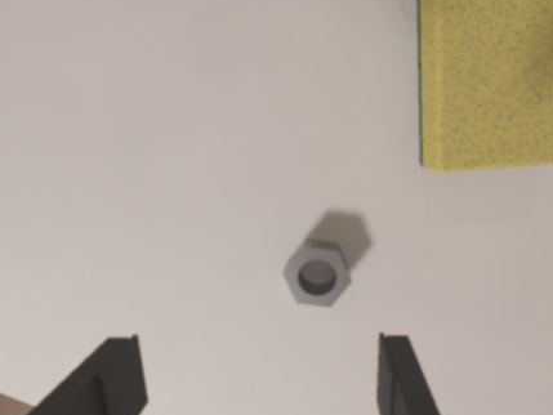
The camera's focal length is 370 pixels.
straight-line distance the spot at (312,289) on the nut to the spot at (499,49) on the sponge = 0.142 m
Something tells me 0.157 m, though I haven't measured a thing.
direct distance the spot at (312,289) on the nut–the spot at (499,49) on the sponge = 0.142 m
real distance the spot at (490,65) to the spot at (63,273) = 0.245 m
